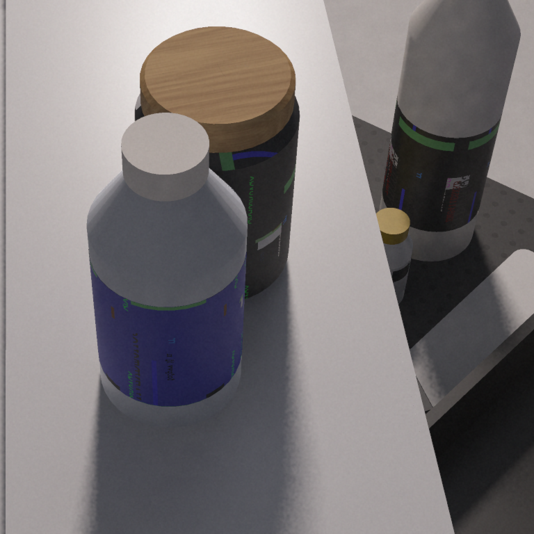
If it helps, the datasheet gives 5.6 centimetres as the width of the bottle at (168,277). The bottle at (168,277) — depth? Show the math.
Real span = 5.6 cm (as stated)
Edges: (90, 270), (245, 270)
Span in pixels = 245 − 90 = 155 px
Focal length ≈ 1310 px
Depth = focal length × real span ÷ span in pixels = 1310 × 5.6 ÷ 155 = 47.3 cm
